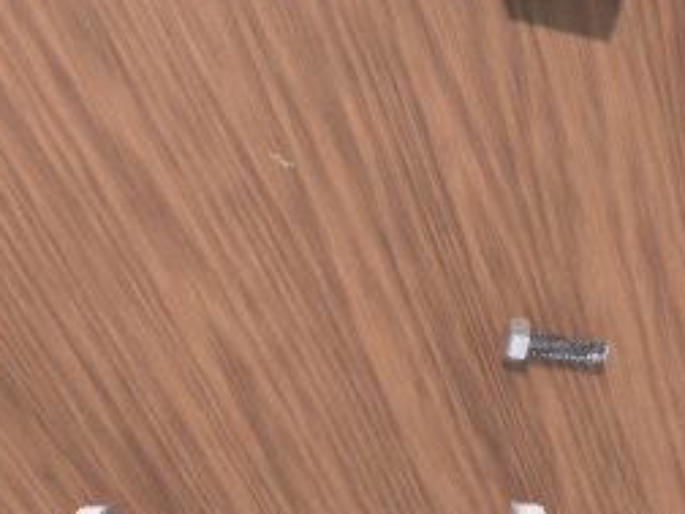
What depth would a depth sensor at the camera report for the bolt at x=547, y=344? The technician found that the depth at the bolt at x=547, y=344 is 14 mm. It looks closer to 14.5 centimeters, so I'd double-check that 14 mm.
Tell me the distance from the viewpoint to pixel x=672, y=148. Around 14.2 centimeters.
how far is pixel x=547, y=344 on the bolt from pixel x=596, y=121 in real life Around 5 centimeters, point to point.
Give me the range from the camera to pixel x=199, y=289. Estimated at 15.1 centimeters.
